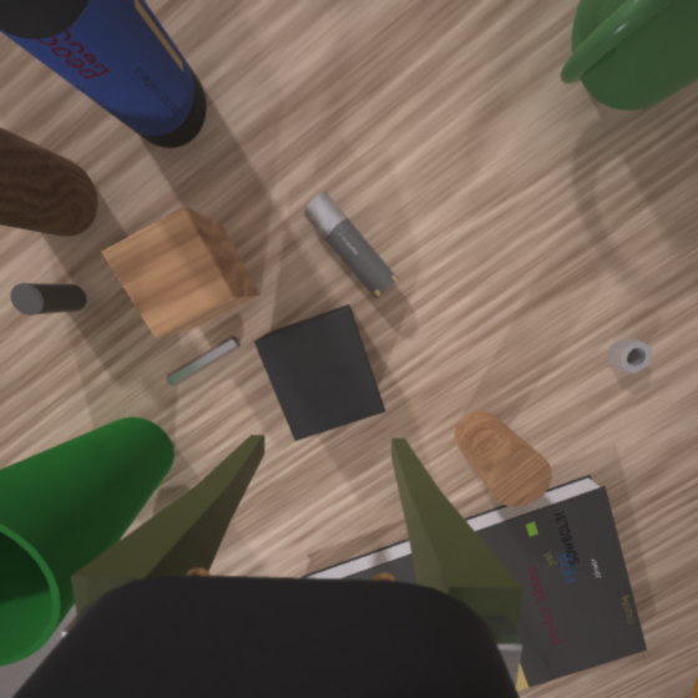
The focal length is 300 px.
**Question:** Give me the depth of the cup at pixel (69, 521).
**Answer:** Approx. 12.7 centimetres

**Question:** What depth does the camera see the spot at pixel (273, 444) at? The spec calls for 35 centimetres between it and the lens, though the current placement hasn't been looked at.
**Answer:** Approx. 21.5 centimetres

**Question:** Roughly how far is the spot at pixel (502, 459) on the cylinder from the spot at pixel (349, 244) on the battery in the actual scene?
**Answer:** Approx. 14.4 centimetres

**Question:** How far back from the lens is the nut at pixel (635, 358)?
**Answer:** Approx. 20.4 centimetres

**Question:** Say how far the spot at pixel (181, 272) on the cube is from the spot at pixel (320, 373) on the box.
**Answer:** Approx. 8.5 centimetres

